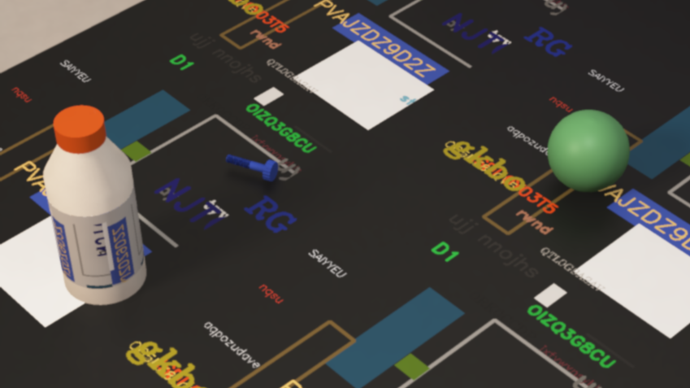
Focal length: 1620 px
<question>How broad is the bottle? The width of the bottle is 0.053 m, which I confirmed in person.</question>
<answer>0.053 m</answer>
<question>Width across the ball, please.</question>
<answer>about 0.056 m</answer>
